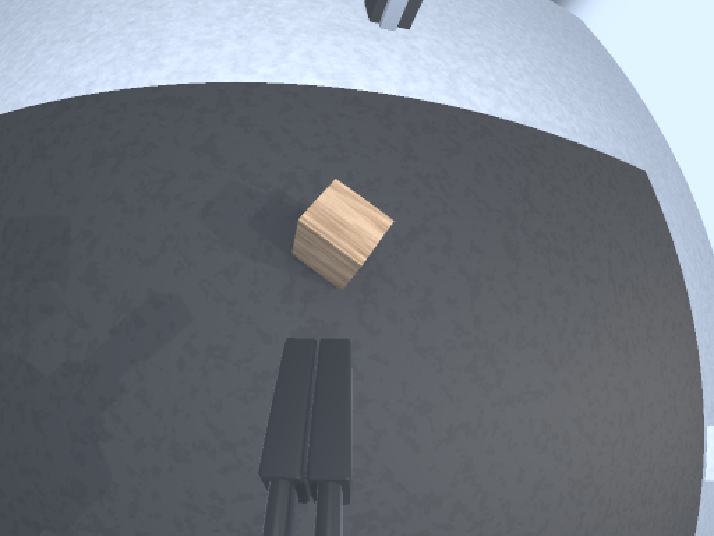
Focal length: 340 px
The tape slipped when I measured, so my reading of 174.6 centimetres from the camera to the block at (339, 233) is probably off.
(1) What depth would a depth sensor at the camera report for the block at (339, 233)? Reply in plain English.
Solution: Measured from the camera, the block at (339, 233) is 18.6 centimetres away.
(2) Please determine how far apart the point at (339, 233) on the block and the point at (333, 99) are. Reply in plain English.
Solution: The 3D distance between the point at (339, 233) on the block and the point at (333, 99) comes to 17.4 centimetres.
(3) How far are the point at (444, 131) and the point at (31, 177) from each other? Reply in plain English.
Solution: Going straight from the point at (444, 131) to the point at (31, 177) covers 39.9 centimetres.
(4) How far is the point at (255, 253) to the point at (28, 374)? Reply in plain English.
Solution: In the real scene, the point at (255, 253) and the point at (28, 374) are separated by 20 centimetres, point to point.
